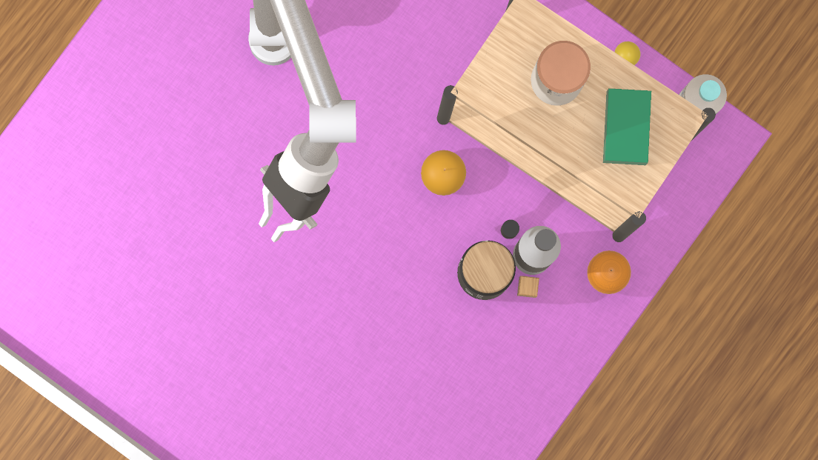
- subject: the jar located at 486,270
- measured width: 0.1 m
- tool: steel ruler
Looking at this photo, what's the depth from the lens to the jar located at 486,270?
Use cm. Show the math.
Actual size ≈ 10.0 cm (from the question)
Opposite edges: (464, 291), (507, 249)
Size in pixels = sqrt((507 - 464)^2 + (291 - 249)^2) = 60 px
Focal length ≈ 2240 px
Distance = focal length * actual size / size in pixels = 2240 * 10.0 / 60 = 373.3 cm
